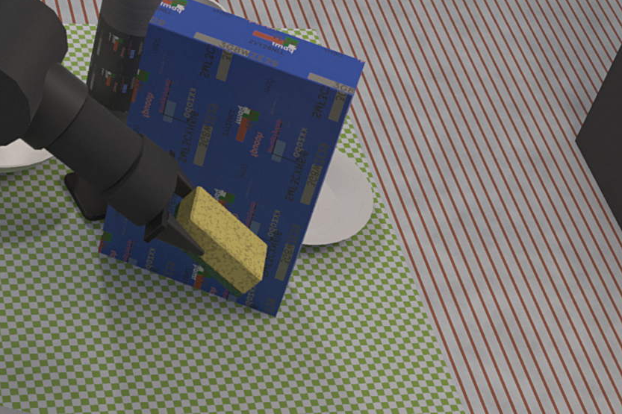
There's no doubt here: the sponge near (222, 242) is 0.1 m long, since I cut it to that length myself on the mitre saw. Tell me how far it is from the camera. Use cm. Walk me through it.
Physical span = 10.0 cm (given)
Edge pixels: (176, 205), (261, 280)
Span in pixels = √((261 - 176)² + (280 - 205)²) = 113 px
Focal length ≈ 1610 px
Distance = focal length · physical span / span in pixels = 1610 · 10.0 / 113 = 142.5 cm
